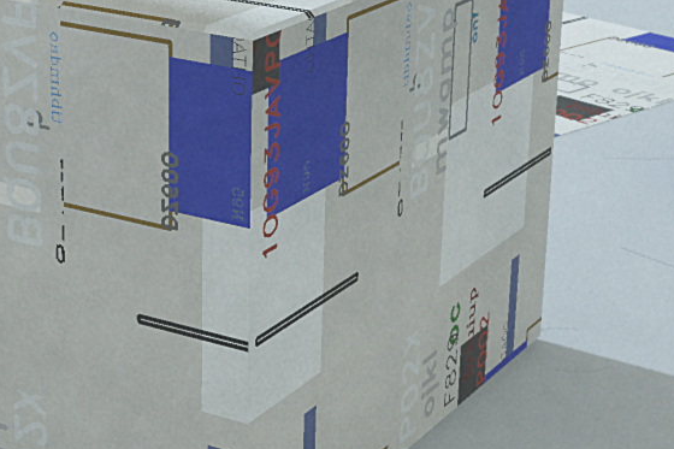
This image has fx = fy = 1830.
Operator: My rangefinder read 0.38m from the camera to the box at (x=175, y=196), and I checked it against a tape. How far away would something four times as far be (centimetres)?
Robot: 152 centimeters
